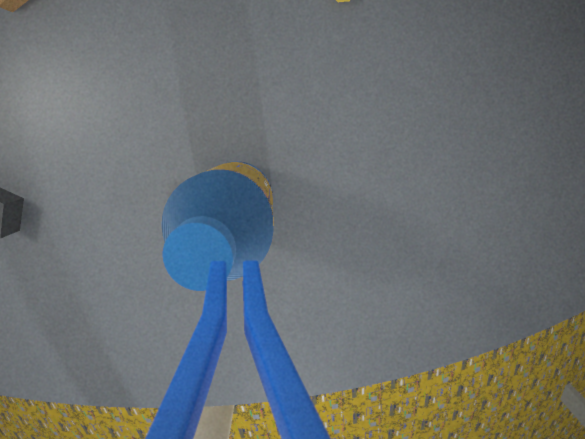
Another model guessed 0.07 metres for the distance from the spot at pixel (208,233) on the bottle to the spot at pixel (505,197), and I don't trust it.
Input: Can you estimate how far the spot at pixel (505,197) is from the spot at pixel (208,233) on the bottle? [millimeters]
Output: ~315 millimeters.
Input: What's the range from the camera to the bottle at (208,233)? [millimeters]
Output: ~134 millimeters.
